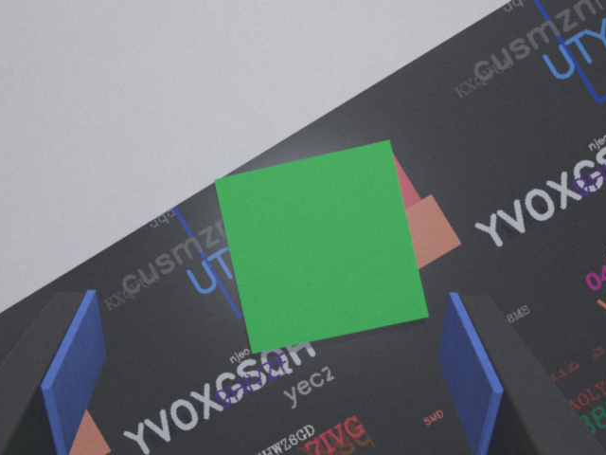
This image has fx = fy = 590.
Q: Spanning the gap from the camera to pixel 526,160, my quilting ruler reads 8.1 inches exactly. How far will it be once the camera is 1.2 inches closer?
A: 6.9 inches
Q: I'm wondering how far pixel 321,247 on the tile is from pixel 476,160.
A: 2.4 inches
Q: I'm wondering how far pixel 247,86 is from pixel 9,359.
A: 5.5 inches
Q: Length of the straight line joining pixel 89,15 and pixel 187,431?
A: 5.9 inches
